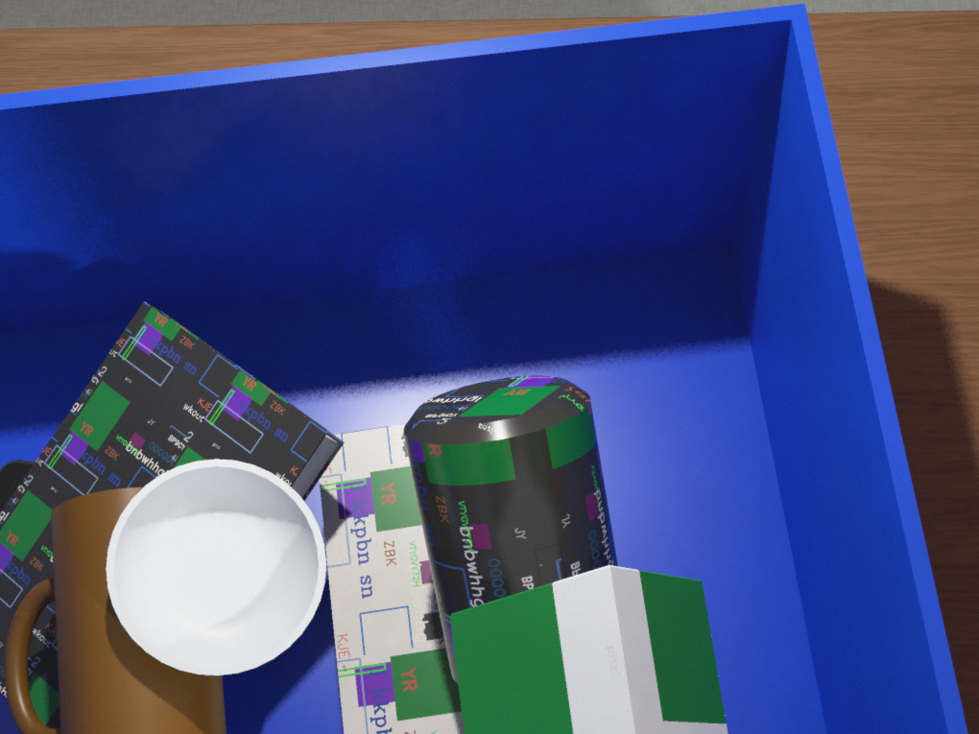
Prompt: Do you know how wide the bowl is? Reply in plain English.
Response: I'd estimate 0.087 m.

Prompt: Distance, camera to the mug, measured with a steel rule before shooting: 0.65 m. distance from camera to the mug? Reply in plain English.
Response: That's given as 0.65 m.

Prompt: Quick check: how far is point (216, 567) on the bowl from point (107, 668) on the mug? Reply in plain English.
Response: 0.055 m

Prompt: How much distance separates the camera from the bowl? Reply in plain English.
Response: 0.665 m from the camera.

